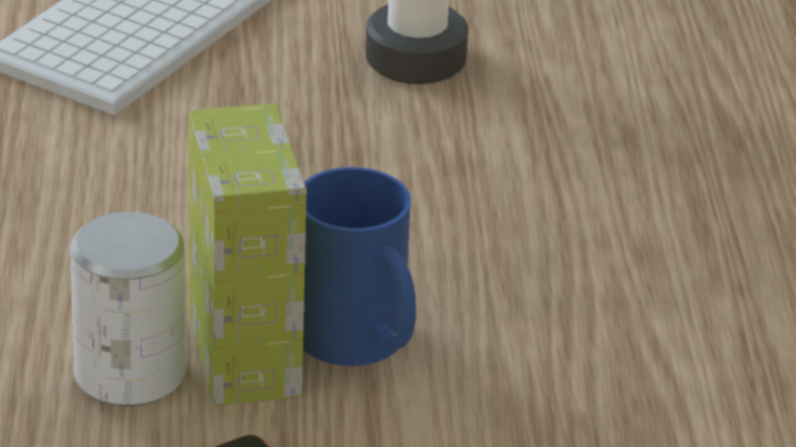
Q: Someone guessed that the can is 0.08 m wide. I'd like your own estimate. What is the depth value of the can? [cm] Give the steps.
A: Real size ≈ 7.3 cm
Endpoints: (71, 310), (184, 307)
Apparent size = √((184 - 71)² + (310 - 307)²) = 113 px
Focal length ≈ 2780 px
Distance = focal length · real size / apparent size = 2780 · 7.3 / 113 = 179.6 cm
